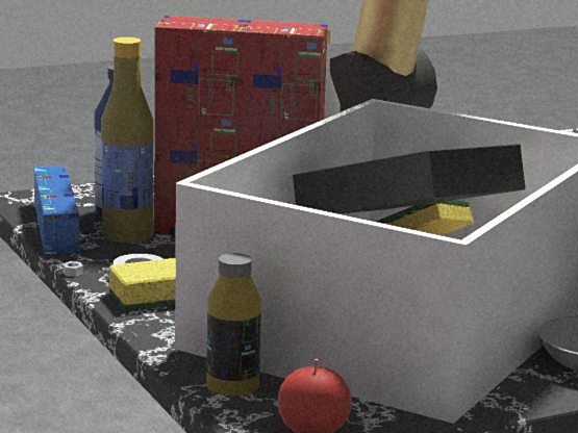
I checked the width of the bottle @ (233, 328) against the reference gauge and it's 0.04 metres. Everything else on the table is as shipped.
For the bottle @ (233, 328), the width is 0.04 metres.
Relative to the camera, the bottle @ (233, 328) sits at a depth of 1.23 metres.
